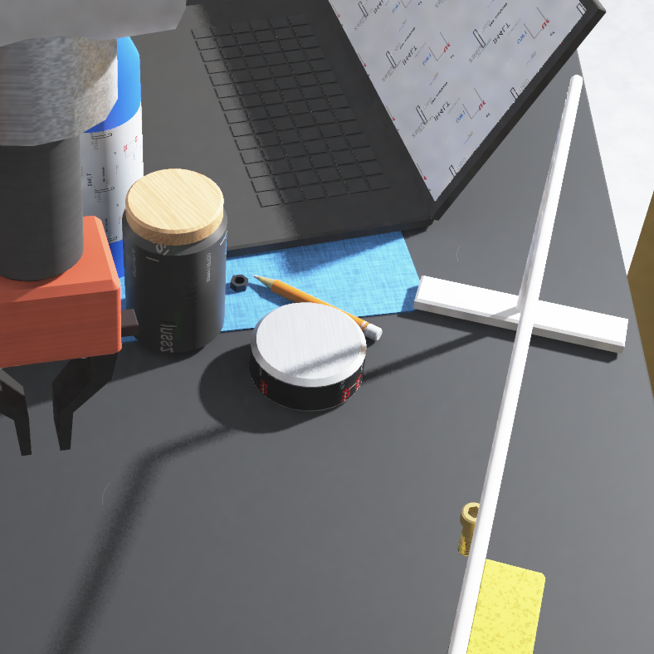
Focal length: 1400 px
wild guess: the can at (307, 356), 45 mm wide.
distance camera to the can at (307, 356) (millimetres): 1013
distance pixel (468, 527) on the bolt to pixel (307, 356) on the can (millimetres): 233
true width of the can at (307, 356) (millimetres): 83
